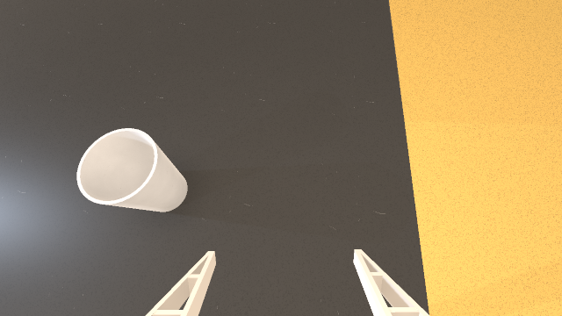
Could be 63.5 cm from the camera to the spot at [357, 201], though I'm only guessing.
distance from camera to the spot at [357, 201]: 30.4 cm.
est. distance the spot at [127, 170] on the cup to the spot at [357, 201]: 27 cm.
